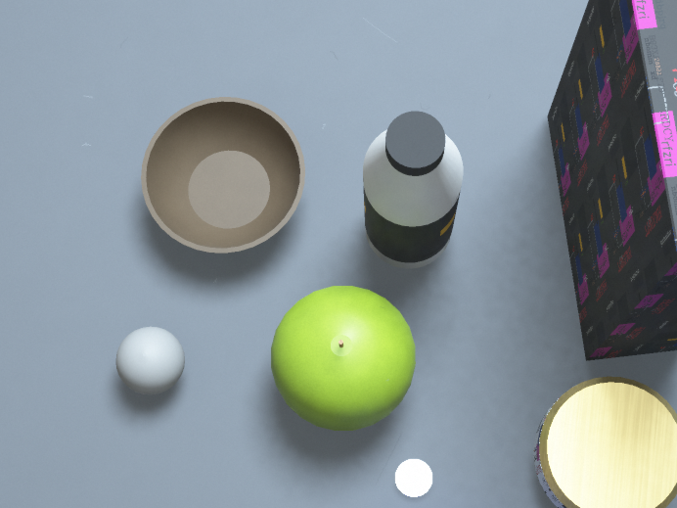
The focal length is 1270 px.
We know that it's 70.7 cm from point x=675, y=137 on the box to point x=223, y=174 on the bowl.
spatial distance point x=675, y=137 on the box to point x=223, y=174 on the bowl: 70.7 cm
